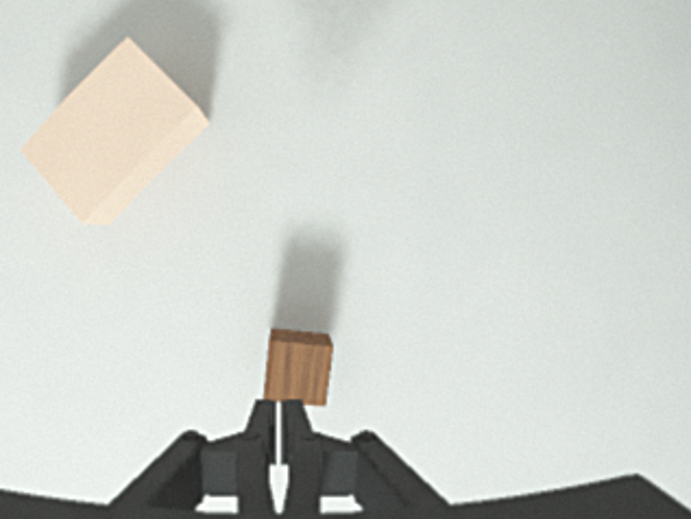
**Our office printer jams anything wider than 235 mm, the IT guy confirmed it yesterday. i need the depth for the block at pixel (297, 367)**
approx. 221 mm

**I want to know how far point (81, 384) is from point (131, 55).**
approx. 173 mm

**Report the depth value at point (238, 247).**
approx. 245 mm

